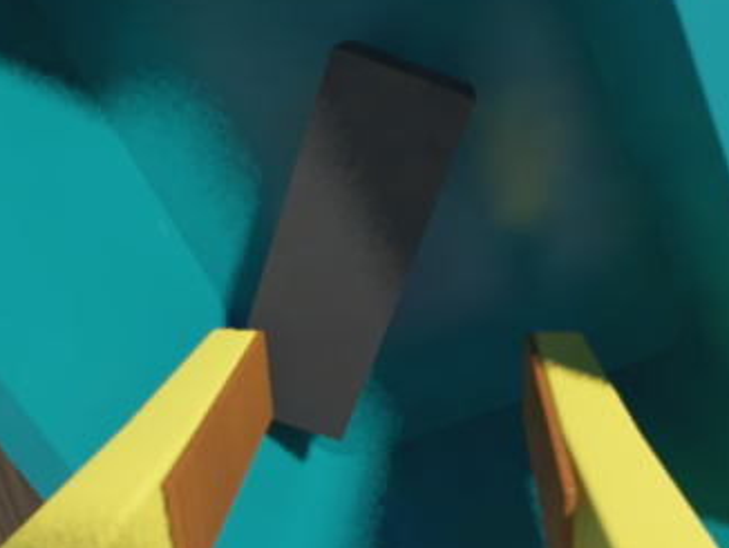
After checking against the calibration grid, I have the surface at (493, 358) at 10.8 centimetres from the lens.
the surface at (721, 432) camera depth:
8.2 centimetres
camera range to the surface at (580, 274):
9.8 centimetres
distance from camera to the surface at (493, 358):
10.8 centimetres
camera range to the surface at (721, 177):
5 centimetres
